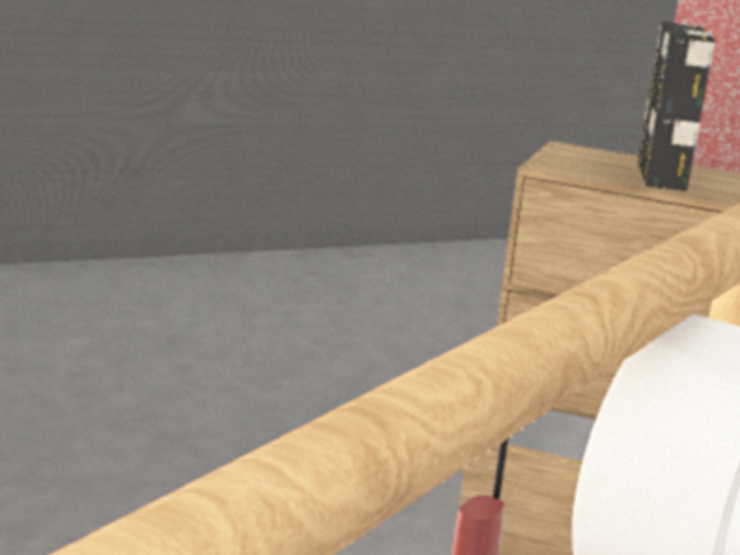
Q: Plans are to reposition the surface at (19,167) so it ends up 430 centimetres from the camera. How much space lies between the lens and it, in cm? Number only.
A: 357.1
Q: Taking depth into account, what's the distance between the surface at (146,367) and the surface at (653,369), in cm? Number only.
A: 271.5
